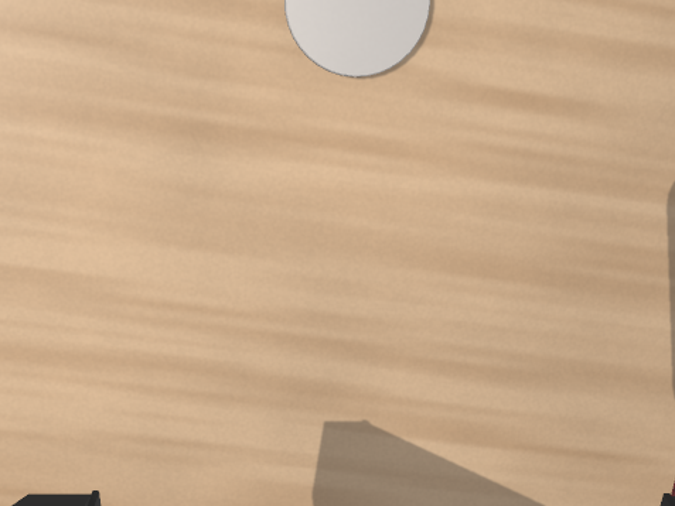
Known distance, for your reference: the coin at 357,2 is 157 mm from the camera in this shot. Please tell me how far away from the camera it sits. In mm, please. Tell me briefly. The distance between the lens and the coin at 357,2 is 157 mm.
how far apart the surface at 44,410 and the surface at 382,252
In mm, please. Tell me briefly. As the crow flies, the surface at 44,410 to the surface at 382,252 is 78 mm.
